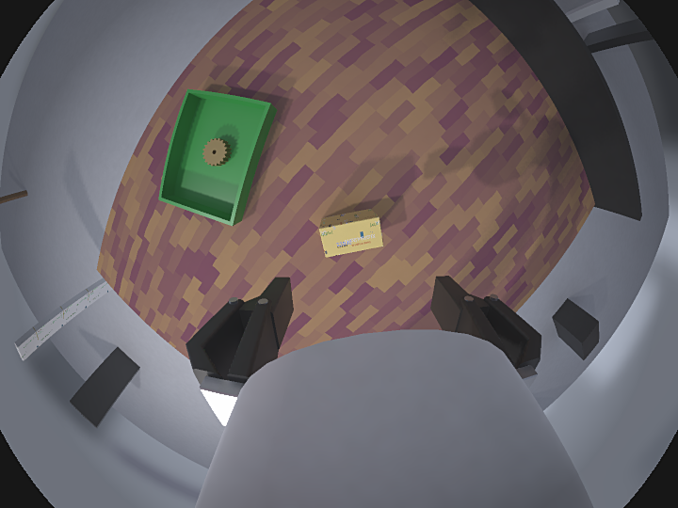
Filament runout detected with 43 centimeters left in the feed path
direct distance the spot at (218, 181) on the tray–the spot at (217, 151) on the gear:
5 centimeters
